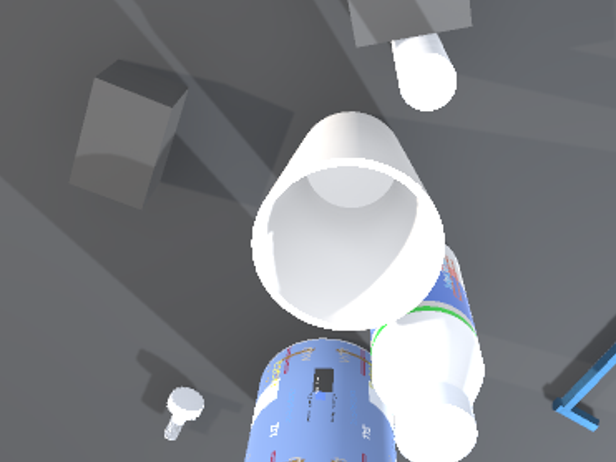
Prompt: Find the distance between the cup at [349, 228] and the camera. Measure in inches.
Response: 13.4 in, roughly.

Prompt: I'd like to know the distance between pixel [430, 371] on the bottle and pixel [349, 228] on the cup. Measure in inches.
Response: It comes to 3.6 in.

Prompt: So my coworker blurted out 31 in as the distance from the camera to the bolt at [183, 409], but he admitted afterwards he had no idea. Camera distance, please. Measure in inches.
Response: 15.6 in or so.

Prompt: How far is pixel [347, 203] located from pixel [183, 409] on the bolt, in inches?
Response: Around 5.7 in.

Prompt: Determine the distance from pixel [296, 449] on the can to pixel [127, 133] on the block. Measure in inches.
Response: The distance is about 6 in.

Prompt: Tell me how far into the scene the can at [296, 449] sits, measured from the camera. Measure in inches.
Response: About 12.3 in from the camera.

